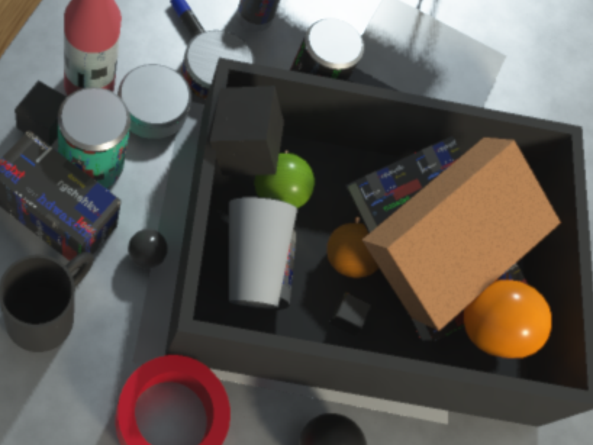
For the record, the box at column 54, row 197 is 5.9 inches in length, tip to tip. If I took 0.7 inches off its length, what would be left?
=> Going by the figure you gave, it's 5.2 inches.
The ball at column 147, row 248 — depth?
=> Depth: 39.4 inches.
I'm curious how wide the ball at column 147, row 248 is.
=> 1.8 inches wide.
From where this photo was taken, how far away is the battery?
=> Depth: 46.6 inches.
